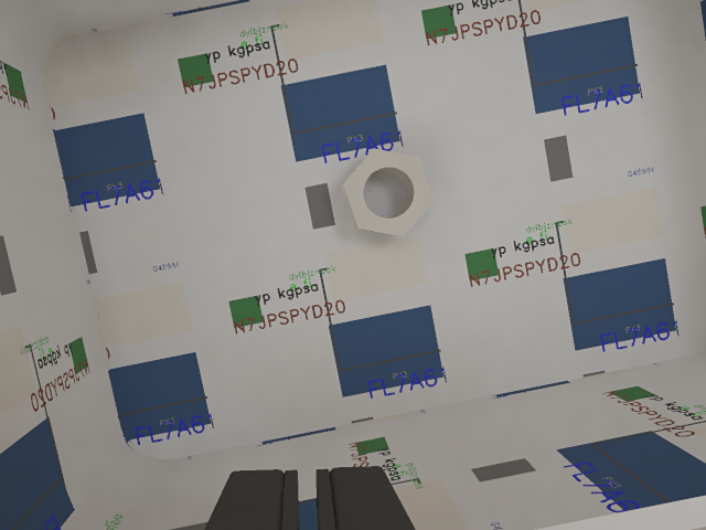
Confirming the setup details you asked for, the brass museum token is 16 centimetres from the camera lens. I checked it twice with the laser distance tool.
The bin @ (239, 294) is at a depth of 20 centimetres.
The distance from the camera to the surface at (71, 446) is 15.7 centimetres.
